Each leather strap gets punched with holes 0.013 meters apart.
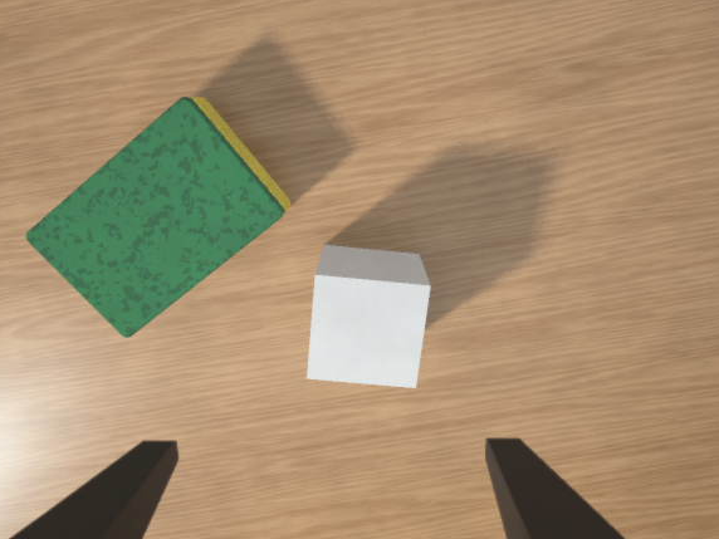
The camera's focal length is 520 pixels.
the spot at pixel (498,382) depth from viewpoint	0.319 meters
